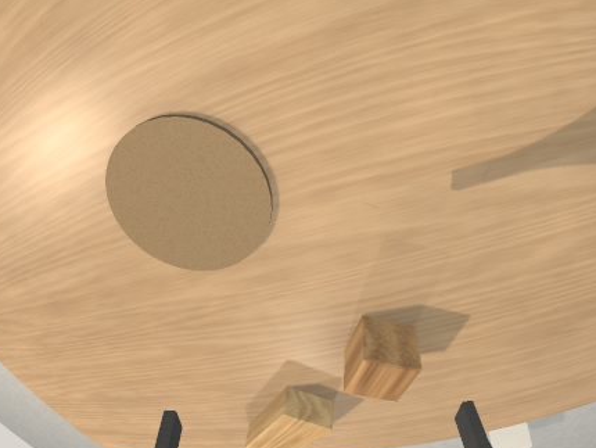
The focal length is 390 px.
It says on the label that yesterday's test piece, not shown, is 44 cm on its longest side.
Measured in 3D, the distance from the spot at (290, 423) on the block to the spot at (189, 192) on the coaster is 21 cm.
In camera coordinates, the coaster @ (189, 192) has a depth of 21 cm.
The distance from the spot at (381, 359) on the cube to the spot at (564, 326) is 15 cm.
